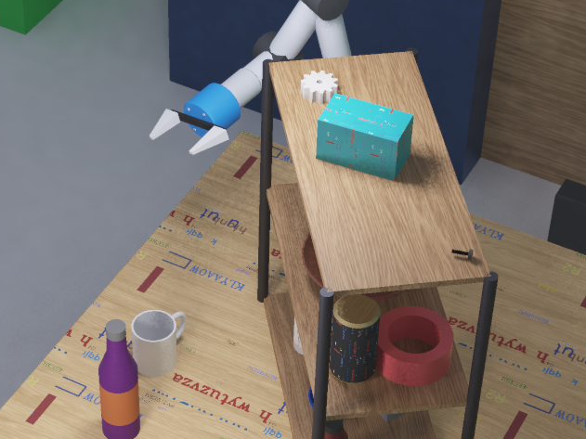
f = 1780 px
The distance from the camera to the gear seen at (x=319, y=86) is 2.61 m.
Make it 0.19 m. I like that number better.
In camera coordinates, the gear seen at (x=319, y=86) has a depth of 2.61 m.
